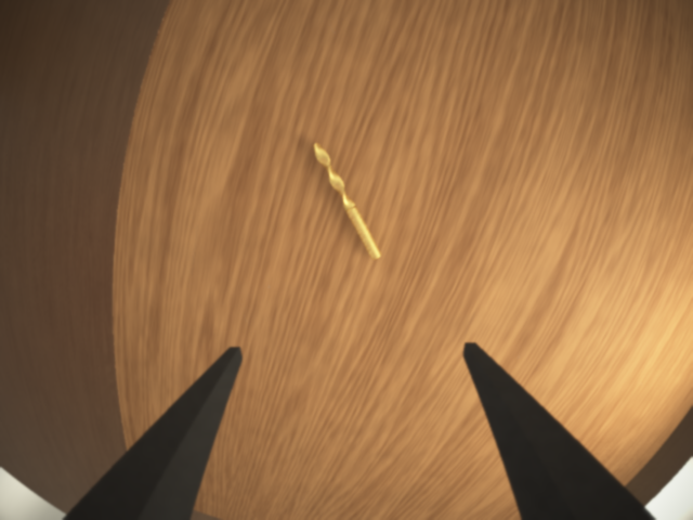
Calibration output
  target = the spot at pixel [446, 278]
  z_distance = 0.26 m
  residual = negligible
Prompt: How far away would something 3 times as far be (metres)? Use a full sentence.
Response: Going by the figure you gave, it's 0.78 m.

